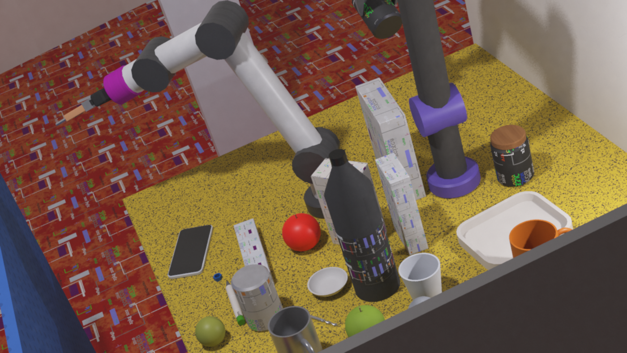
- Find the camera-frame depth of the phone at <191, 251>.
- around 2.2 m
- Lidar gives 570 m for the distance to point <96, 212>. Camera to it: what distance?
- I think there's been a mix-up: it looks like 3.7 m, not 570 m.
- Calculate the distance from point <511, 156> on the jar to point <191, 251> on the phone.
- around 0.7 m
